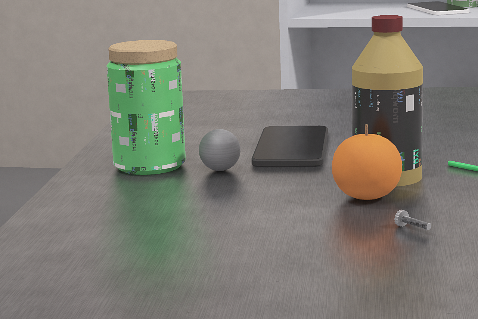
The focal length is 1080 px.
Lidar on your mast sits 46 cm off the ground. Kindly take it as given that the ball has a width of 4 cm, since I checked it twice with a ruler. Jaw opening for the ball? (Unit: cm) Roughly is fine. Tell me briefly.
According to the information above, 4 cm.

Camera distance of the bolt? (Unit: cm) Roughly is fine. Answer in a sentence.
The camera is 86 cm from the bolt.

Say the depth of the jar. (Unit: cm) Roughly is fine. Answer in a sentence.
The depth is 103 cm.

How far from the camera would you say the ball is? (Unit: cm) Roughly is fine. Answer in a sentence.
The depth is 103 cm.

